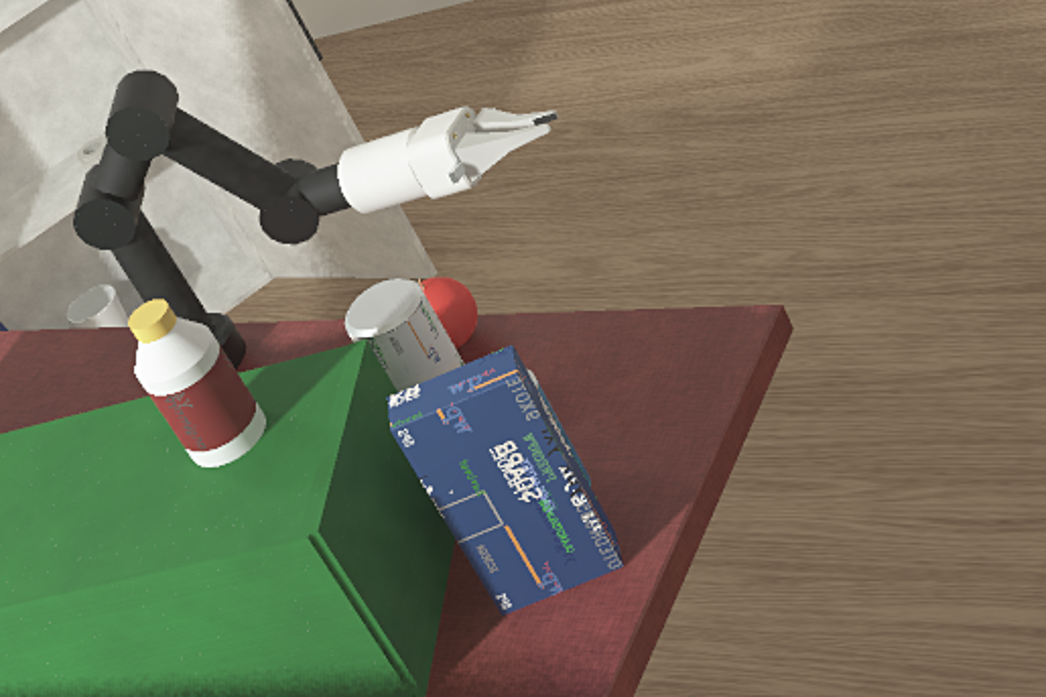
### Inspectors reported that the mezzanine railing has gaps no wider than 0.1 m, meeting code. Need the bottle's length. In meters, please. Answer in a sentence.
The longest visible dimension of the bottle is 0.13 m.

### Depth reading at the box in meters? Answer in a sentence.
The camera is separated from the box by 1.53 m.

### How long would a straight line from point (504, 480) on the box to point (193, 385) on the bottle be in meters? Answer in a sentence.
From point (504, 480) on the box to point (193, 385) on the bottle it is 0.22 m.

